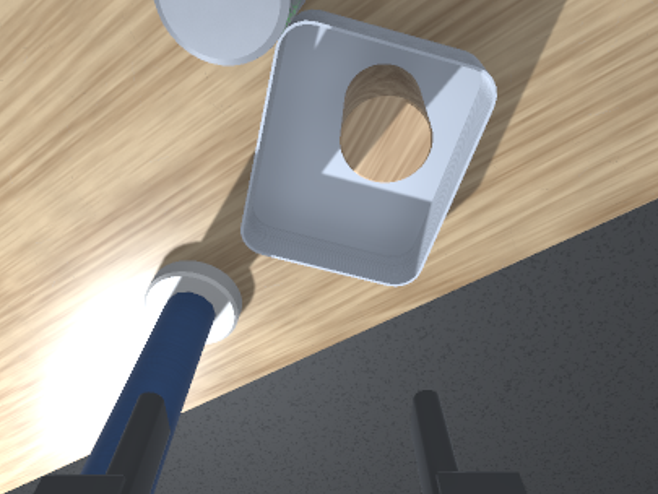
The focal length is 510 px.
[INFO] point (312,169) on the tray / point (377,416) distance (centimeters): 132.4
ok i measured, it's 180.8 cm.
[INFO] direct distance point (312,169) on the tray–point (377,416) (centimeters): 180.8
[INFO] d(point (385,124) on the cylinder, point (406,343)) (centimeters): 159.8
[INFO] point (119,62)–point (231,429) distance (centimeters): 204.1
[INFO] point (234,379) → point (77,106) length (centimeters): 43.3
